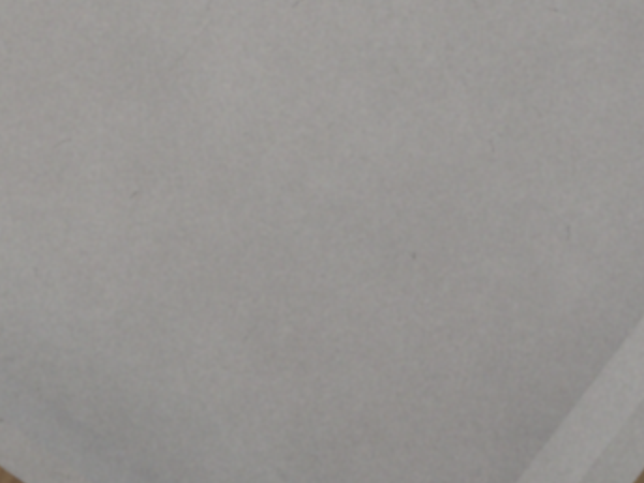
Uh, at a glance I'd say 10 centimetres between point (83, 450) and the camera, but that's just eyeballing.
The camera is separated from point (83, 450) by 15 centimetres.
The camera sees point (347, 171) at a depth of 16 centimetres.
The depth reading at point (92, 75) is 16 centimetres.
